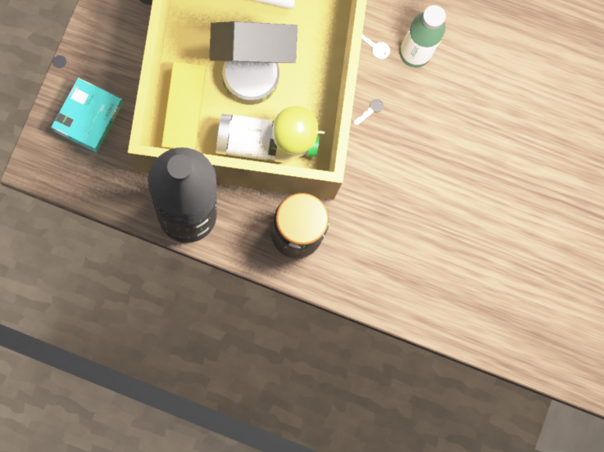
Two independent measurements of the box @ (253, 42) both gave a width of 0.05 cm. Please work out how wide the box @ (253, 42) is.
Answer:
0.05 cm can't be right. It looks like about 0.05 metres.
